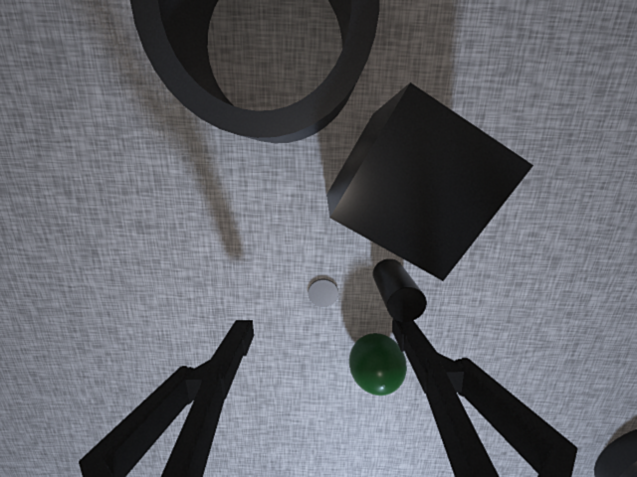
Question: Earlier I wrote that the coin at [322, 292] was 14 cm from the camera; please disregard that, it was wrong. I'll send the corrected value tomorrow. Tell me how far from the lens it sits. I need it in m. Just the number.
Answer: 0.192

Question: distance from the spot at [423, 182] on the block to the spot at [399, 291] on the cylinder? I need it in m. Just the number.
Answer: 0.067

